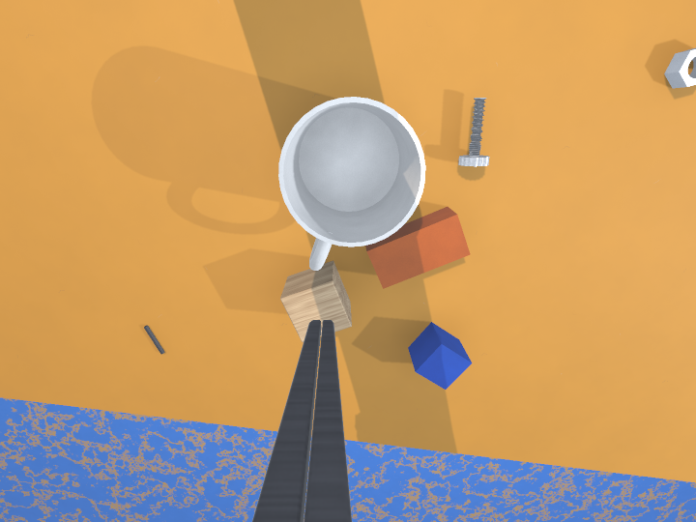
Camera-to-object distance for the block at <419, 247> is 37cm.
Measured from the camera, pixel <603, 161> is 37.6cm away.
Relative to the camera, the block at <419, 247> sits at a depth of 37cm.
